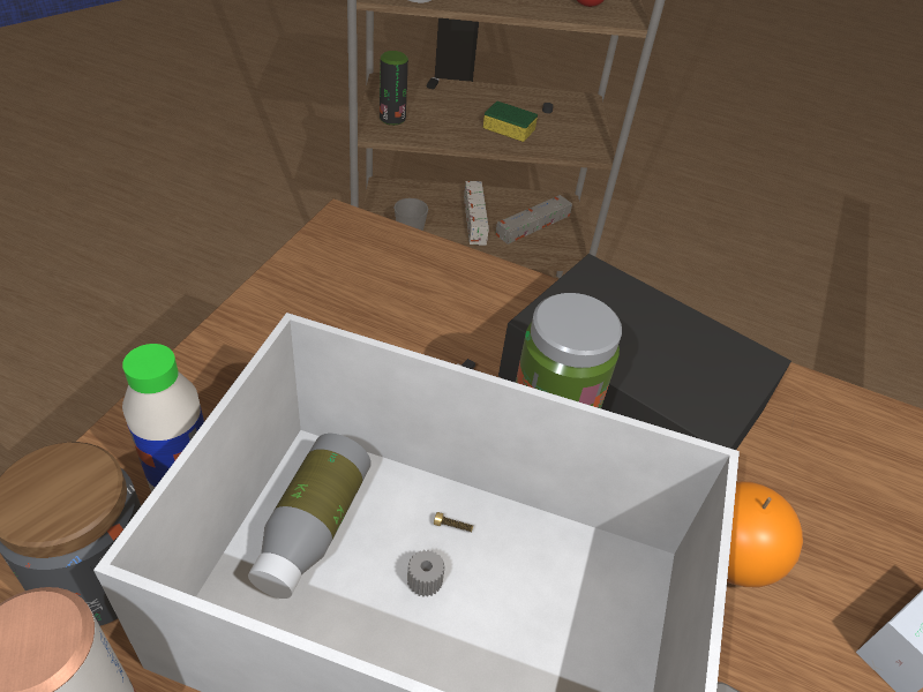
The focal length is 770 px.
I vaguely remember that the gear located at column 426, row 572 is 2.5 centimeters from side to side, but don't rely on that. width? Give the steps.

Distance from the camera ≈ 49.8 cm
Edge pixels: (407, 573), (443, 573)
Size in pixels = 443 - 407 = 36 px
Real size = distance from the camera * size in pixels / focal length = 49.8 * 36 / 770 = 2.3 cm
